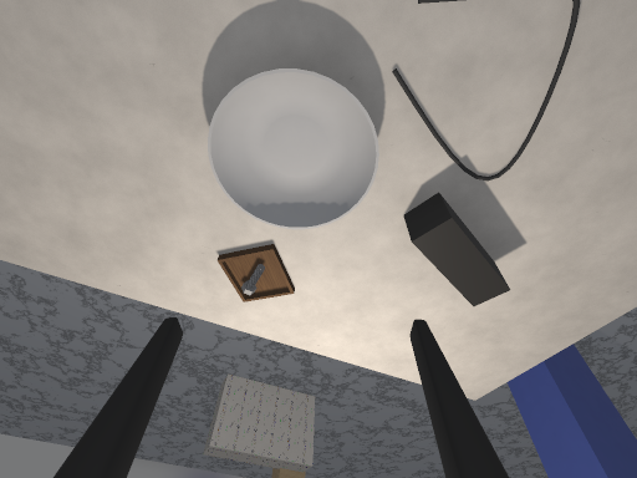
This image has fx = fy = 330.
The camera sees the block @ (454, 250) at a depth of 388mm.
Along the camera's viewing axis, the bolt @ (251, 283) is 485mm out.
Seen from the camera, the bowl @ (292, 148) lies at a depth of 367mm.
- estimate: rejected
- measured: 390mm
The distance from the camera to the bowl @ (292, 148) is 390mm.
